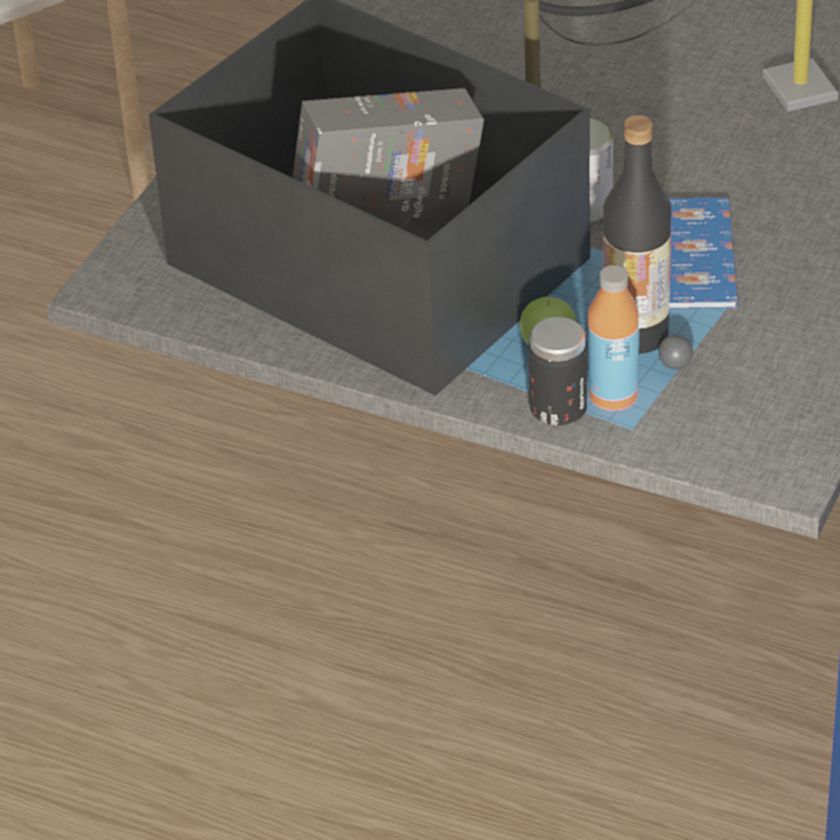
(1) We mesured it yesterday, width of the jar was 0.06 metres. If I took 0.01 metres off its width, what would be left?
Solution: 0.05 metres.
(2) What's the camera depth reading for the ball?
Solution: 3.23 metres.
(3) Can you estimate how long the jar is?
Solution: 0.11 metres.
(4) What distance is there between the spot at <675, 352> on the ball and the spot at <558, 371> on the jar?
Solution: 0.16 metres.
